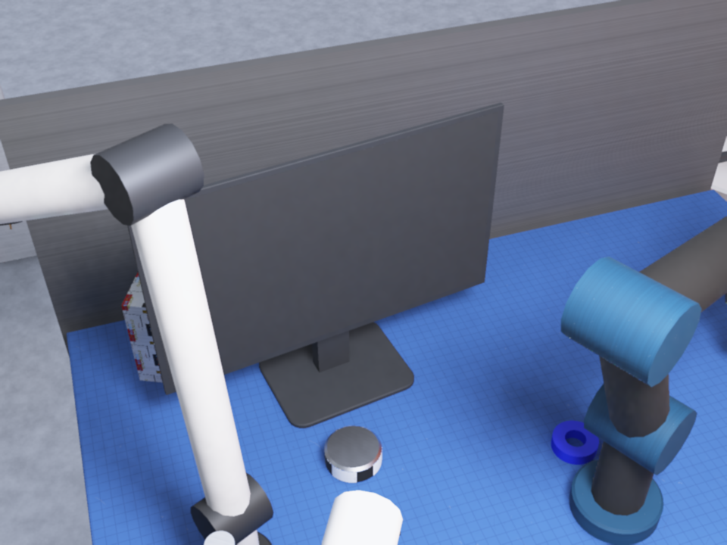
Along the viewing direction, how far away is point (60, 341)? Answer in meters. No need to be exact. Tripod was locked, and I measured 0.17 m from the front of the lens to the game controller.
2.9
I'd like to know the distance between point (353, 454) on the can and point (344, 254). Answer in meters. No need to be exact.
0.3
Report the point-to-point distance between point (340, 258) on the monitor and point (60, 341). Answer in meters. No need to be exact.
1.8
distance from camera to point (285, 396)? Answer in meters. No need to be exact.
1.4
